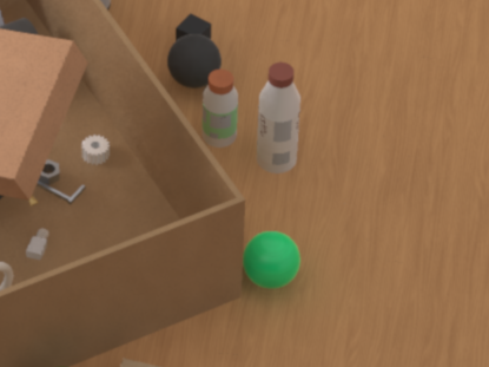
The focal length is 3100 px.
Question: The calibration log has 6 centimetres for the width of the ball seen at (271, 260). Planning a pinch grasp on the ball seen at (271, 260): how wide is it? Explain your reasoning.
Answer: Physical span = 6.0 cm (your figure)
No estimate is needed, so the answer is 6.0 cm.
